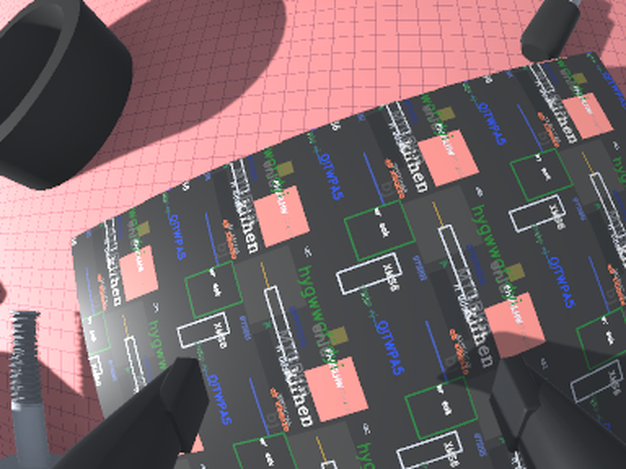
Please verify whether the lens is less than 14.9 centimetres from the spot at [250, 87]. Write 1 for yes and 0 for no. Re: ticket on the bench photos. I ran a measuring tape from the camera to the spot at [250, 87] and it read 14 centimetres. 1
